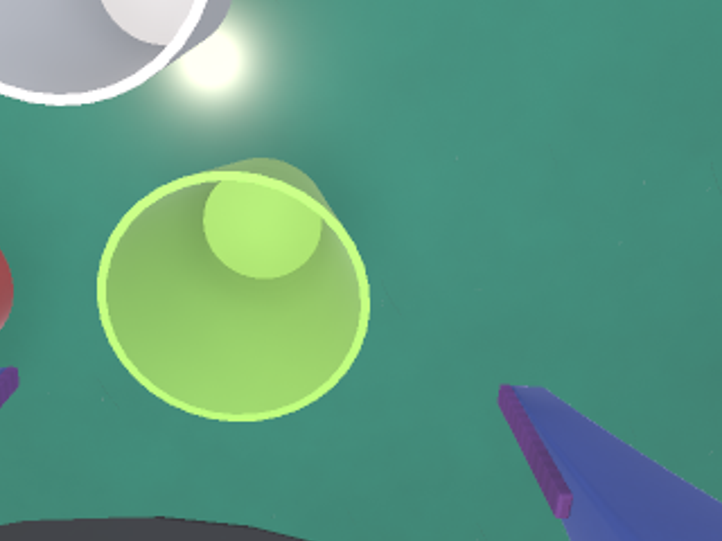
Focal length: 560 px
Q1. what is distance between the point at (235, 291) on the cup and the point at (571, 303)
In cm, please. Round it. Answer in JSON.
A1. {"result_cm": 17}

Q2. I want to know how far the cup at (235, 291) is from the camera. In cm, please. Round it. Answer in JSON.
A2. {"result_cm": 27}

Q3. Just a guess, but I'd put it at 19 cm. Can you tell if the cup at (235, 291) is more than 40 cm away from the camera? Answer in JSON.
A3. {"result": false}

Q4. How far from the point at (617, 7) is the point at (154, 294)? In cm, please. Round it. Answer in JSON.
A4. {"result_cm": 23}

